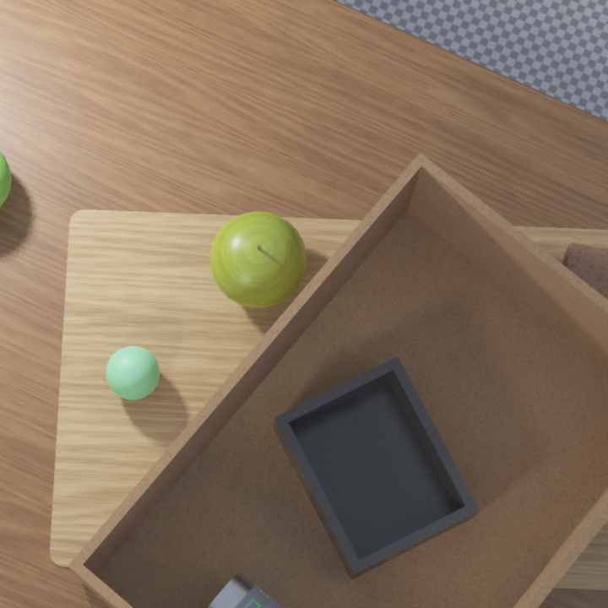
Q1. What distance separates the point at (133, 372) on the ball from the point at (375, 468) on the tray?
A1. around 0.19 m

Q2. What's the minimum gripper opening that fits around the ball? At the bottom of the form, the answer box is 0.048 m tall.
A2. around 0.04 m

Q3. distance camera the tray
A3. around 1.49 m

